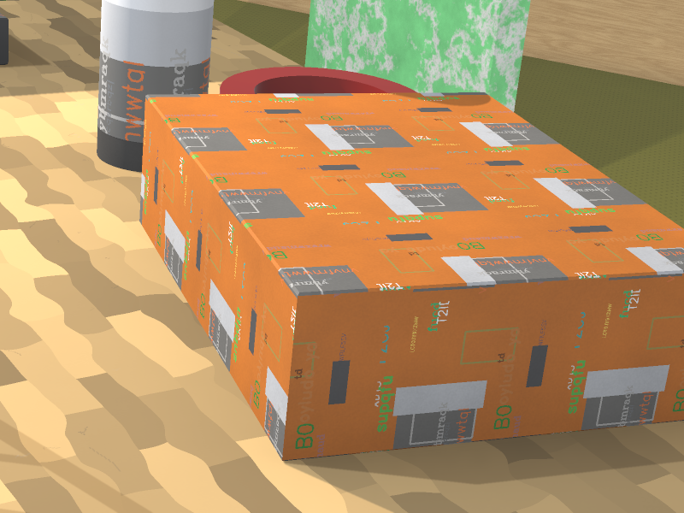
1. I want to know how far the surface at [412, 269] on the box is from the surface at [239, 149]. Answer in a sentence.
The 3D distance between the surface at [412, 269] on the box and the surface at [239, 149] comes to 12.2 cm.
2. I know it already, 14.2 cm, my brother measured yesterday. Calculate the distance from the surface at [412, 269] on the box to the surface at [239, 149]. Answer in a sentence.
A string stretched from the surface at [412, 269] on the box to the surface at [239, 149] would measure 14.2 cm.
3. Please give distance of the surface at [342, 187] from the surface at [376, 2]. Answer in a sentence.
Between the surface at [342, 187] and the surface at [376, 2], the distance is 258.8 cm.
